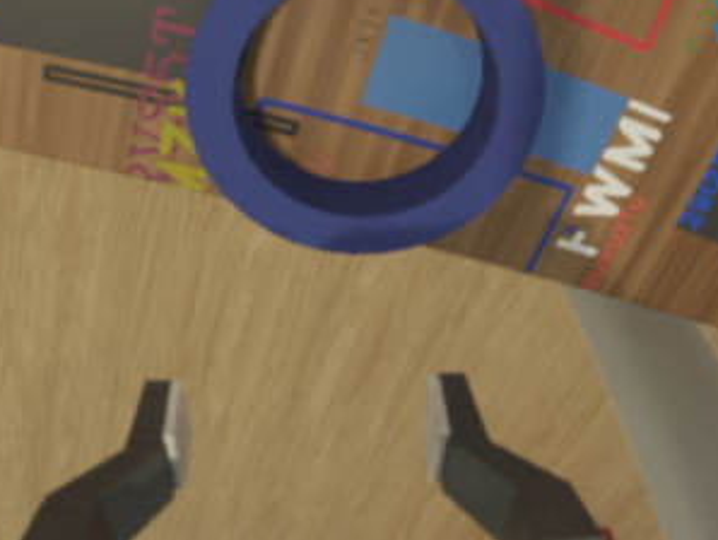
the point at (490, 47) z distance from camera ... 20 centimetres.
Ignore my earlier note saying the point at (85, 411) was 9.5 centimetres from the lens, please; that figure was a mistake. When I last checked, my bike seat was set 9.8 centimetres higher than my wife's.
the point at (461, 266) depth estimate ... 121.8 centimetres.
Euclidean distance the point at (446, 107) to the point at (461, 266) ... 99.6 centimetres.
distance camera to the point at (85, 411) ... 136 centimetres.
